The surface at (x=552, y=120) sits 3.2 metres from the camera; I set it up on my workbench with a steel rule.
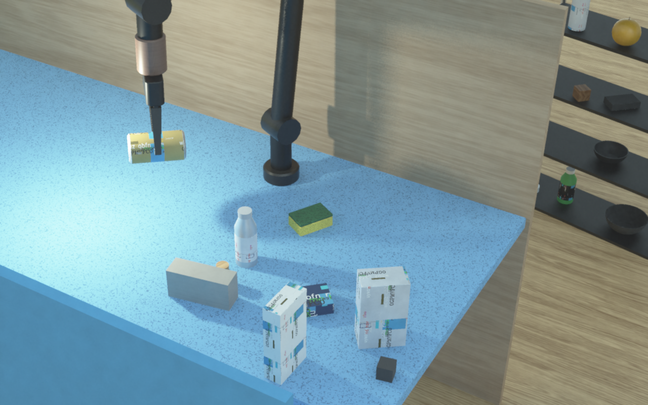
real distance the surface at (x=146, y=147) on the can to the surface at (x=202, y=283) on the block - 0.3 metres
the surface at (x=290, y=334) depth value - 1.5 metres
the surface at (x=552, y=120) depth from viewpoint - 3.2 metres
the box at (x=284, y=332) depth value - 1.5 metres
